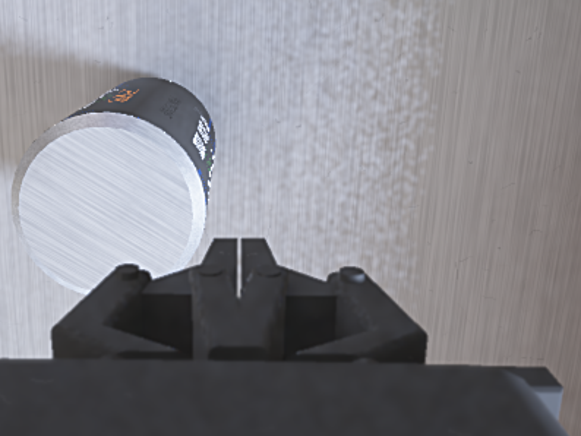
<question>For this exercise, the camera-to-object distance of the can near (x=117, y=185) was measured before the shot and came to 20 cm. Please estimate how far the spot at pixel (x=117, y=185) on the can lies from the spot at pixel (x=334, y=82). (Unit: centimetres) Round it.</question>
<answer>15</answer>
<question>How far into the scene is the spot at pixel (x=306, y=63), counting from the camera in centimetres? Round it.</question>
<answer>31</answer>
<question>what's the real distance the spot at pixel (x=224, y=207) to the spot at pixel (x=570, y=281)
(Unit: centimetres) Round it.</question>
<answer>20</answer>
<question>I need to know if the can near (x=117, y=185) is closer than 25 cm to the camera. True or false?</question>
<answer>True.</answer>
